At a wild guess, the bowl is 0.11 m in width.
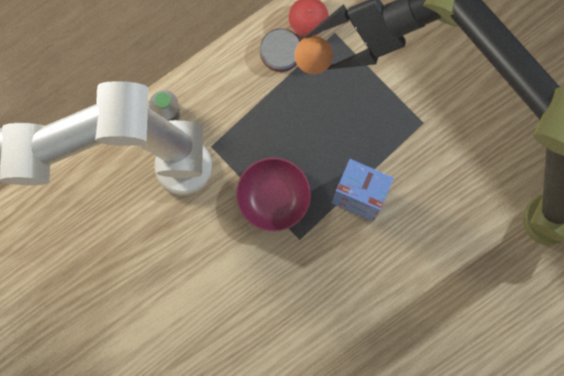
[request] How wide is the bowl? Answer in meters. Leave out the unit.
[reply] 0.14
